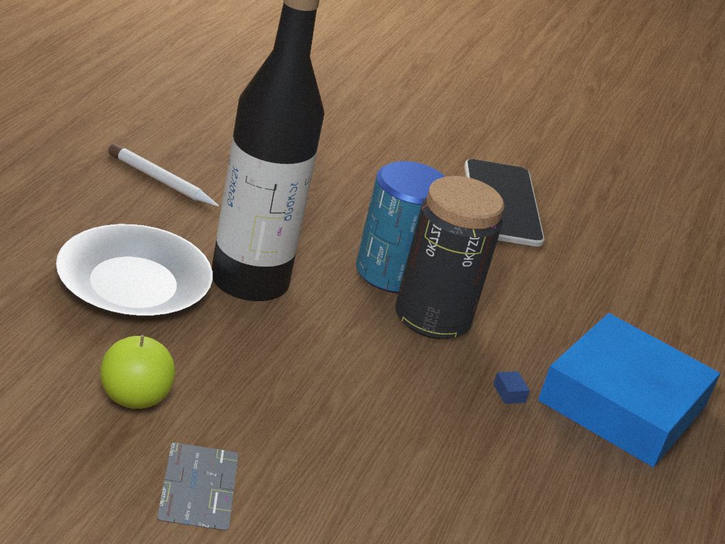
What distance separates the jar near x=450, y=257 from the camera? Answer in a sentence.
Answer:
The z-distance from the camera to the jar near x=450, y=257 is 46.5 in.
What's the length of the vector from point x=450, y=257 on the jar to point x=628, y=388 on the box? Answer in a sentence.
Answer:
Measured in 3D, the distance from point x=450, y=257 on the jar to point x=628, y=388 on the box is 7.6 in.
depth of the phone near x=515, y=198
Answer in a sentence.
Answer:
The phone near x=515, y=198 has a depth from the camera of 57.8 in.
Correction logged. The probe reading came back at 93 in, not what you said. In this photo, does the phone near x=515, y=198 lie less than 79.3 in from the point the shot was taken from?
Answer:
no
